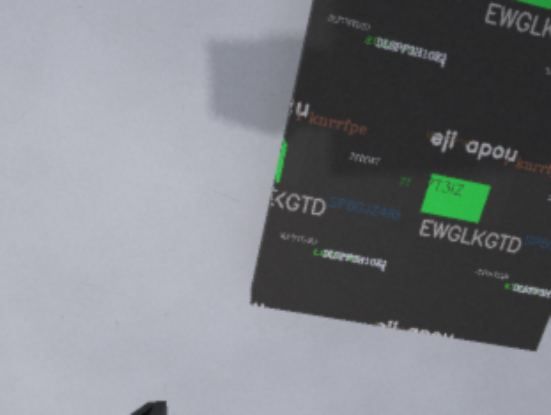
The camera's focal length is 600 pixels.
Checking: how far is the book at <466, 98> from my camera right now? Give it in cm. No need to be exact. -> 22 cm or so.
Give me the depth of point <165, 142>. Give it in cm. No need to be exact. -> The depth is 23 cm.
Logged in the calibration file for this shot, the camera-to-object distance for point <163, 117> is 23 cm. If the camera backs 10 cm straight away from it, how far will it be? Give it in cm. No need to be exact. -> Going by the figure you gave, it's 33 cm.
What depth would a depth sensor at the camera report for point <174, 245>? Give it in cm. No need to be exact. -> 25 cm.
